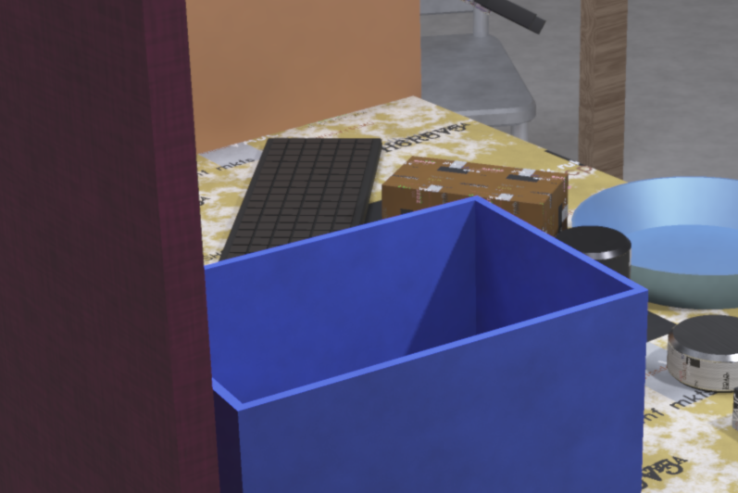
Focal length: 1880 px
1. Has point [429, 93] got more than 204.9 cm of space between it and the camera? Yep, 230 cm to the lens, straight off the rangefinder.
Yes.
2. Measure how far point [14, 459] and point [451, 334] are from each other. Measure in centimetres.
36.3 cm.
